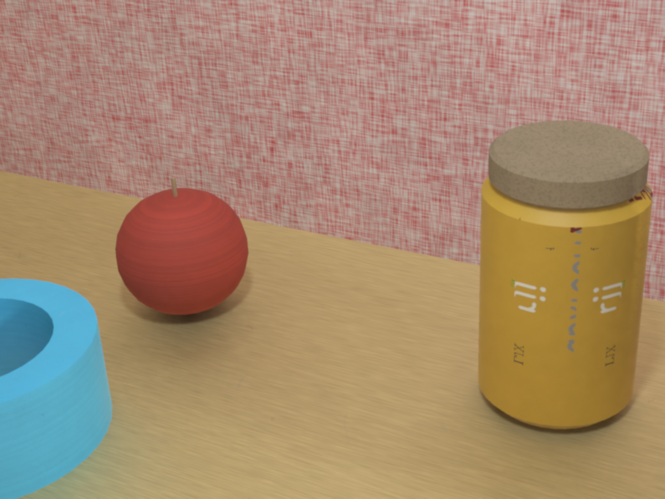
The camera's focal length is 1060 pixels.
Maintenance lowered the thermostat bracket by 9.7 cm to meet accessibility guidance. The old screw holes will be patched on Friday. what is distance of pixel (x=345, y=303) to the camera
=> roughly 58.2 cm
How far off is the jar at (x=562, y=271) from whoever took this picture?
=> roughly 43.1 cm
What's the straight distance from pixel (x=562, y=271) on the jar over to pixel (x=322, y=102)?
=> roughly 41.3 cm
